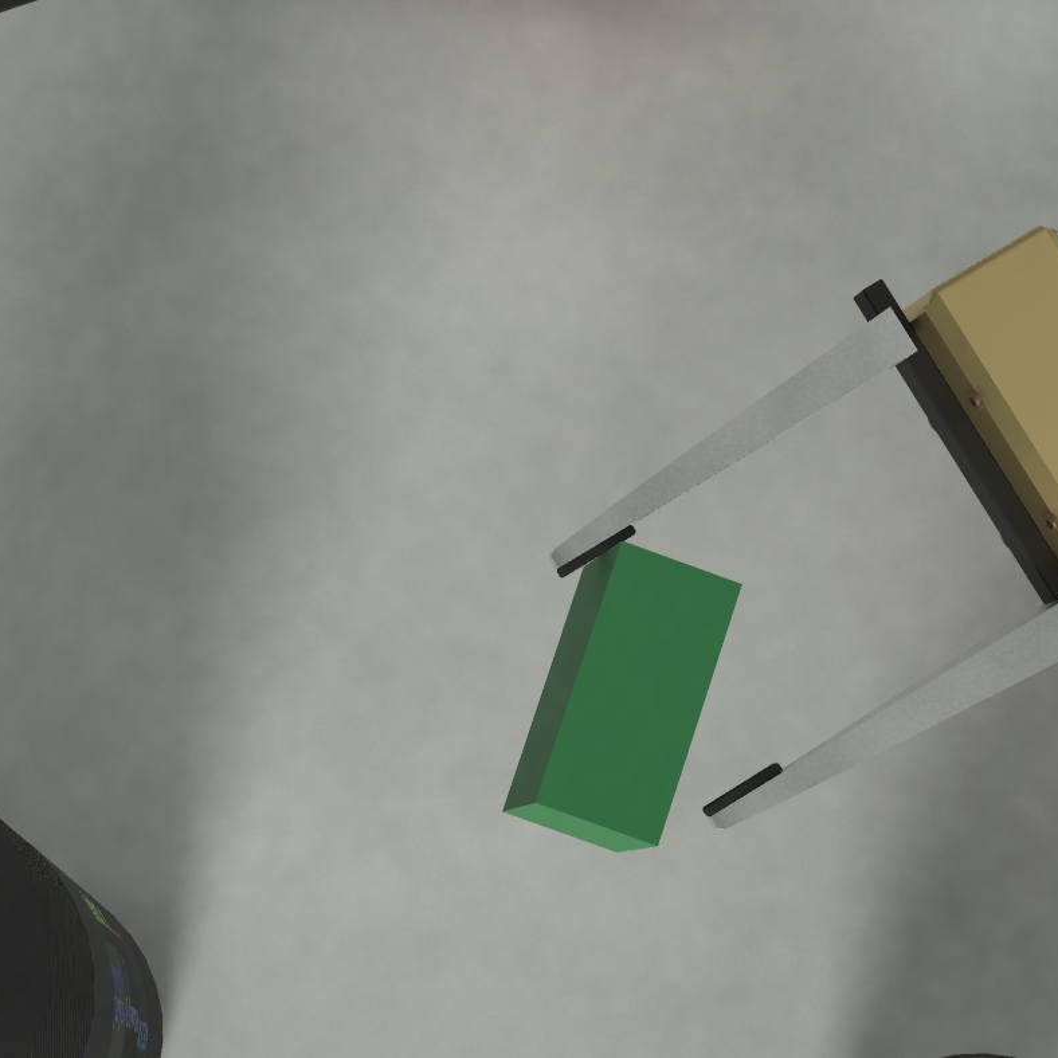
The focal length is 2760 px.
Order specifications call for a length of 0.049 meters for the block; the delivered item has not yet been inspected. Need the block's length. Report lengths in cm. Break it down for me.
Distance ≈ 63.4 cm
Edges: (577, 837), (670, 558)
Size in the image = sqrt((670 - 577)^2 + (837 - 558)^2) = 294 px
Real size = distance * size in the image / focal length = 63.4 * 294 / 2760 = 6.8 cm
